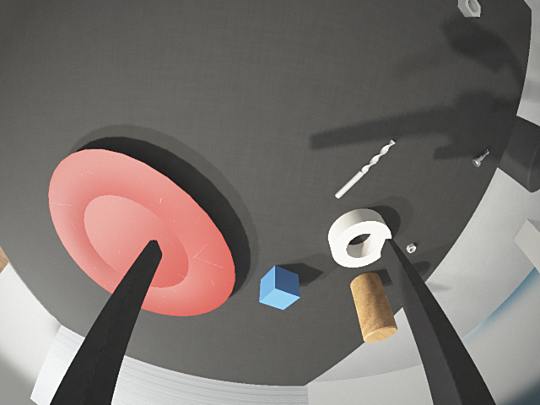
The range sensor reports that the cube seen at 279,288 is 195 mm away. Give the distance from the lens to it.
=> 195 mm.
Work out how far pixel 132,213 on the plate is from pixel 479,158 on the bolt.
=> I get 327 mm.
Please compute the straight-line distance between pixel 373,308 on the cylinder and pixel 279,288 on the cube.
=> It comes to 95 mm.
